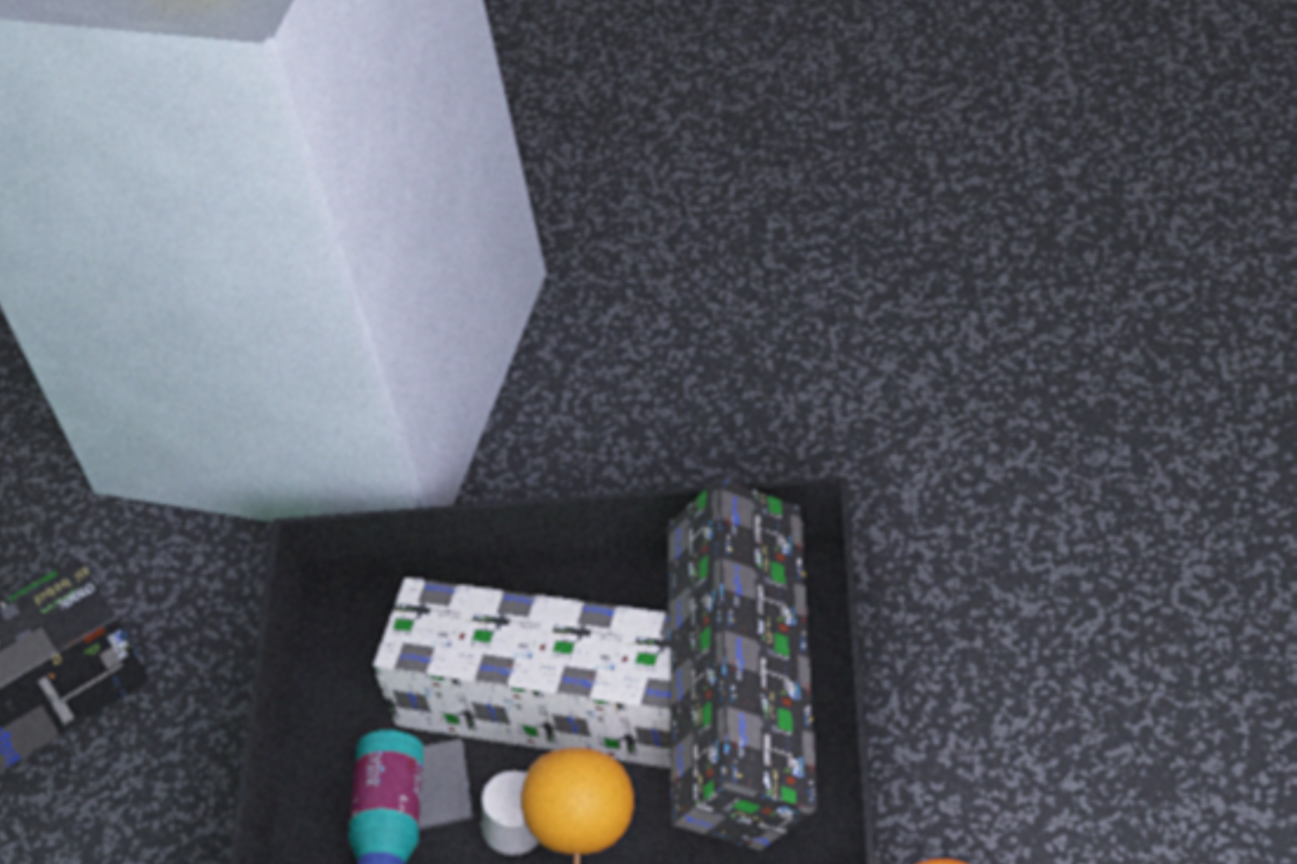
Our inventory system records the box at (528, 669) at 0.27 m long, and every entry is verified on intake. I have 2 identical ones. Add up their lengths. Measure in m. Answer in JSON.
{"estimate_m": 0.54}

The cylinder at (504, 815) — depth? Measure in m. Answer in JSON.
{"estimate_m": 1.99}

